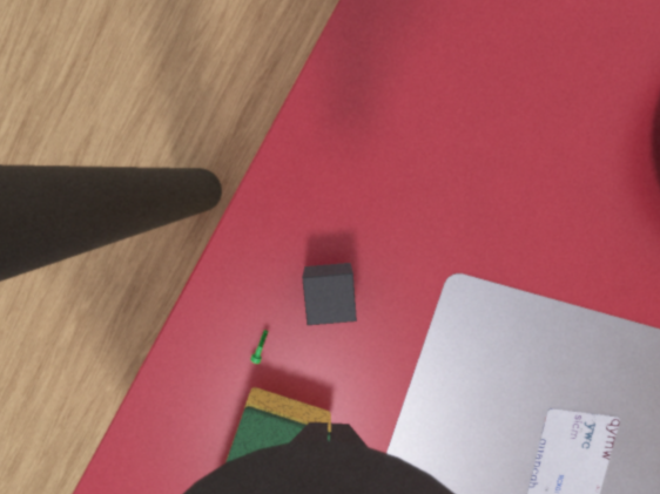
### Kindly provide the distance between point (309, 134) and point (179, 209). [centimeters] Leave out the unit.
42

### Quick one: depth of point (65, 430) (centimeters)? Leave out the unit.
99.1

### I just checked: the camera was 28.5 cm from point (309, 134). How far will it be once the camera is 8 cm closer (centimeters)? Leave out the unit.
20.5

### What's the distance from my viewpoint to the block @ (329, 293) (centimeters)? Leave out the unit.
27.1

